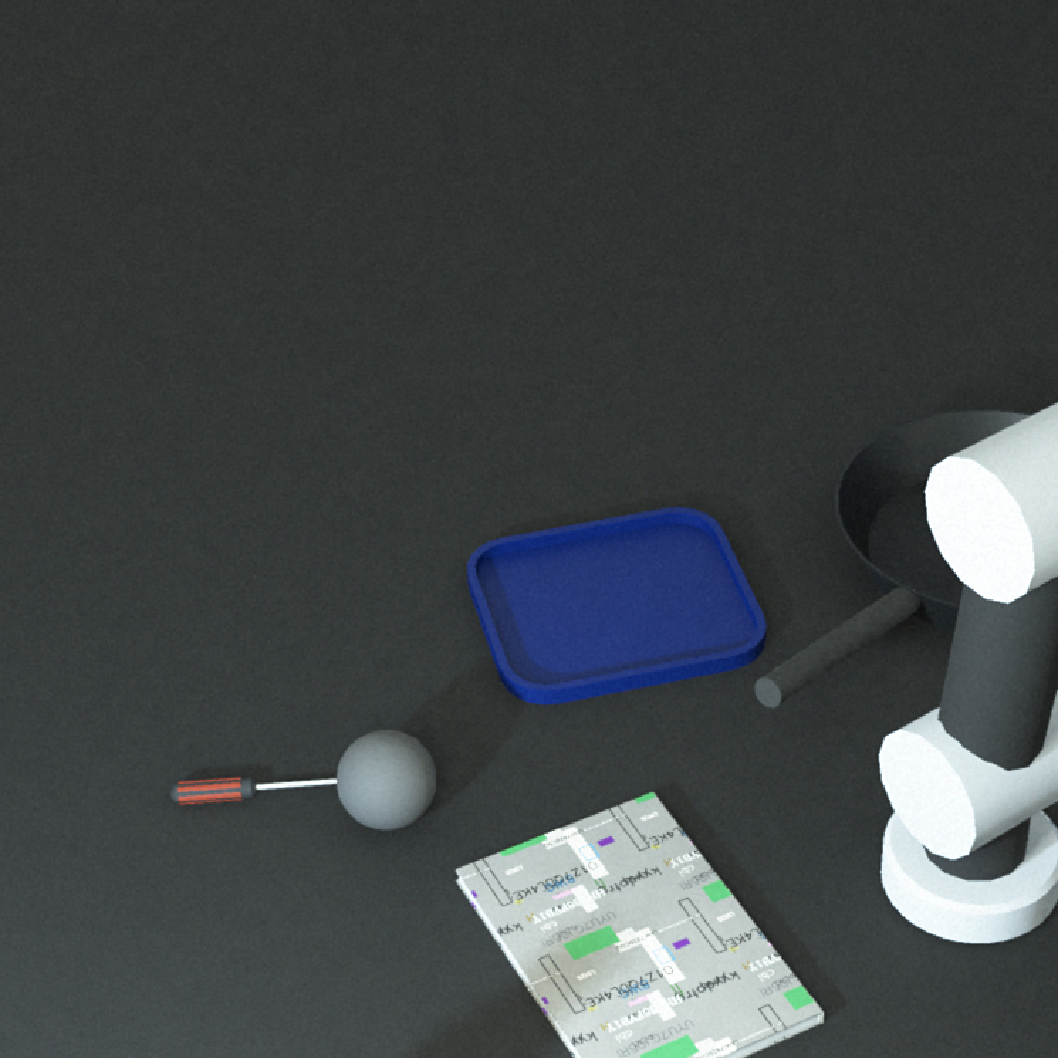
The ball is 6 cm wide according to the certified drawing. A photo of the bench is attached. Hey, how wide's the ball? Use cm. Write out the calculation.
Physical size ≈ 6.0 cm (your figure)
No estimate is needed, so the answer is 6.0 cm.
